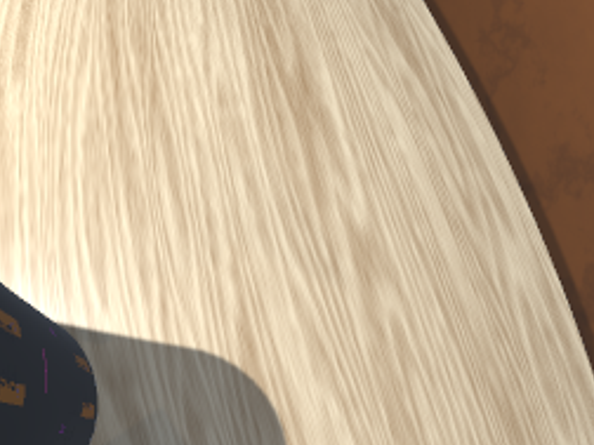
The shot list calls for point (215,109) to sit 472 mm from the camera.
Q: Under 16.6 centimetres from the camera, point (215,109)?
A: No.
